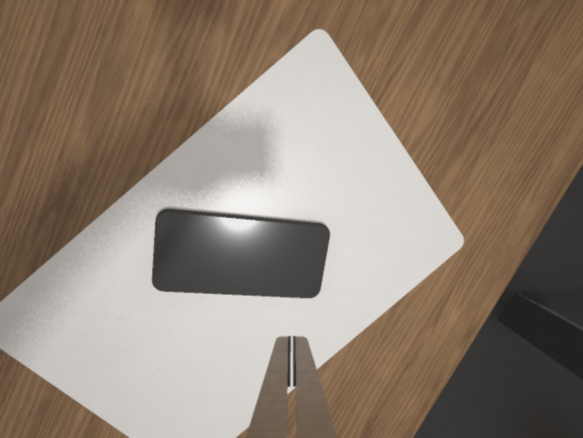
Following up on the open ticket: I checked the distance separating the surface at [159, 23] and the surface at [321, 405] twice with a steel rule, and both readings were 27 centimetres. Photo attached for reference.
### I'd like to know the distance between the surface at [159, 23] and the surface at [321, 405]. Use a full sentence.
The straight-line distance between the surface at [159, 23] and the surface at [321, 405] is 27 centimetres.

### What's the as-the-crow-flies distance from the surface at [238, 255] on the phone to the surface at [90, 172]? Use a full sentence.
Measured point to point, the surface at [238, 255] on the phone and the surface at [90, 172] are 13.2 centimetres apart.

